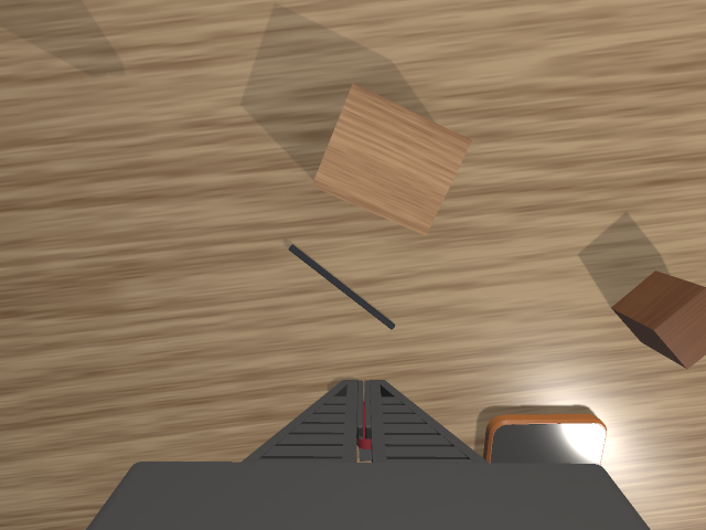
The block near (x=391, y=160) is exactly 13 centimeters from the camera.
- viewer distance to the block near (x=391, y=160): 13 centimeters
